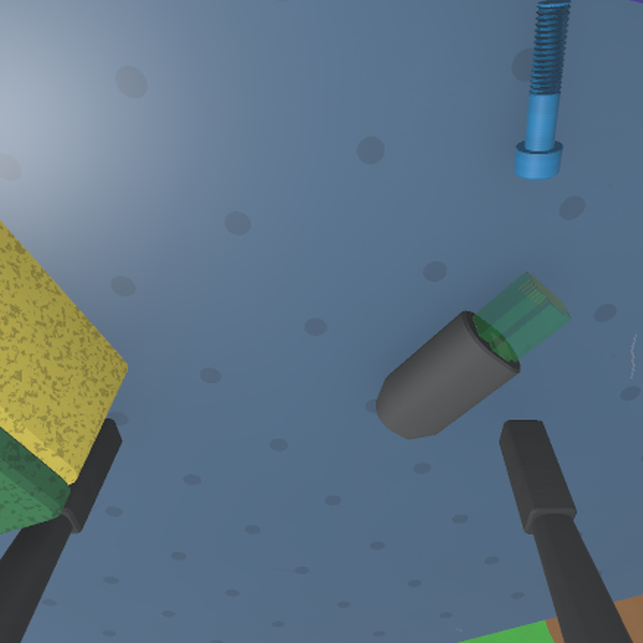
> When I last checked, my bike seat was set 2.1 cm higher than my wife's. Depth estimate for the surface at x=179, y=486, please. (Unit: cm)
15.2 cm
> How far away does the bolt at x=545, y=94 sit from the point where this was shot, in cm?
8.1 cm
